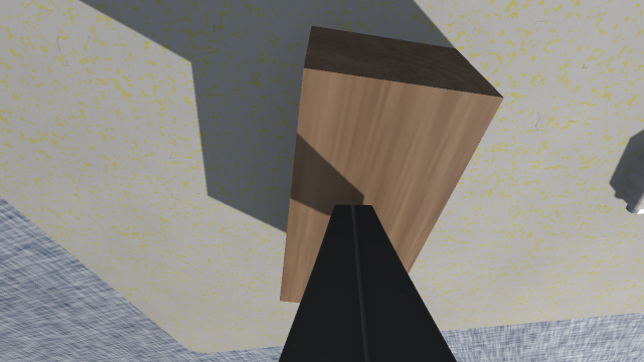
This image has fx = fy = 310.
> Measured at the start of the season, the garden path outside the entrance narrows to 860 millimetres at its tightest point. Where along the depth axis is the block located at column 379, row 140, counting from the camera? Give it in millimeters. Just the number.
94
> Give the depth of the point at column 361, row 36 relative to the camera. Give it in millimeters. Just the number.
111
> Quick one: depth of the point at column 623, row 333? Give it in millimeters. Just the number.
256
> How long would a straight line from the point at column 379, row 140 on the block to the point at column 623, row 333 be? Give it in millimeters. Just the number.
311
